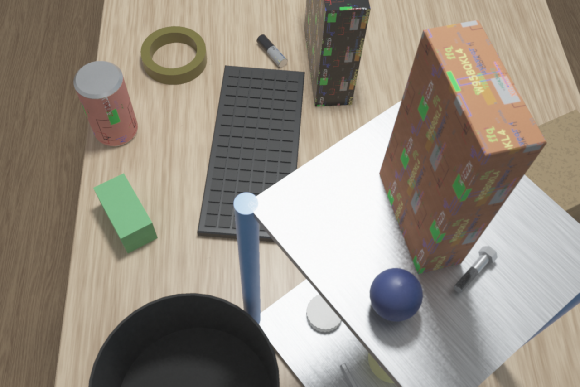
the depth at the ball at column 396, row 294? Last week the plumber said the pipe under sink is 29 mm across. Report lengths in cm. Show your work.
Actual span ≈ 3.8 cm
Edge pixels: (369, 294), (422, 294)
Apparent span = 422 - 369 = 53 px
Focal length ≈ 610 px
Distance = focal length * actual span / apparent span = 610 * 3.8 / 53 = 43.7 cm
